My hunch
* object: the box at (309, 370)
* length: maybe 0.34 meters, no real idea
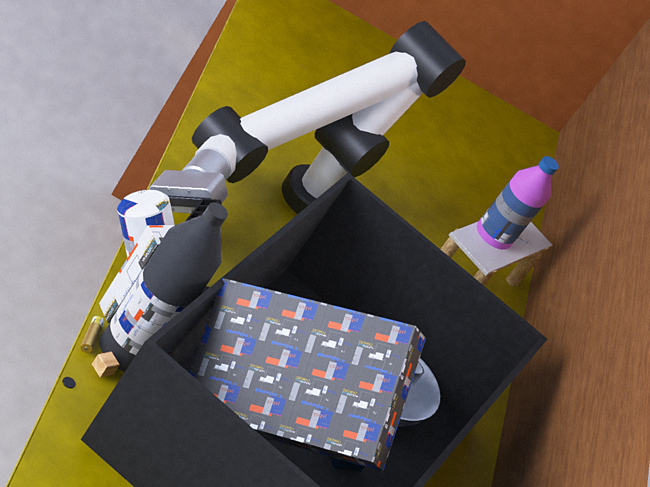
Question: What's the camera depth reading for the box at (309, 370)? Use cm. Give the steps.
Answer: True size ~ 29.8 cm
Endpoints: (201, 342), (405, 400)
Size in the image = sqrt((405 - 201)**2 + (400 - 342)**2) = 212 px
Focal length ~ 1970 px
Distance from the camera = focal length * true size / size in the image = 1970 * 29.8 / 212 = 276.9 cm
